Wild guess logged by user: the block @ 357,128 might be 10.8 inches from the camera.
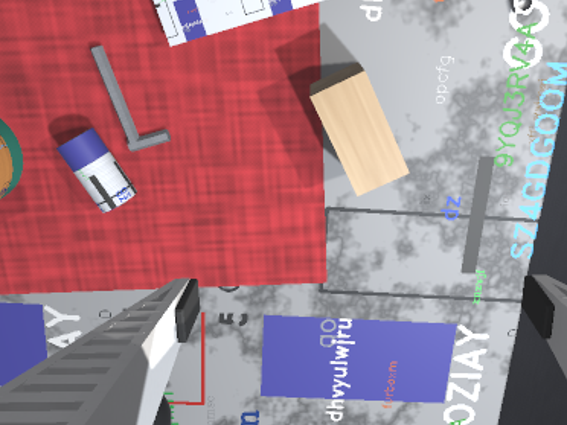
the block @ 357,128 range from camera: 13.4 inches
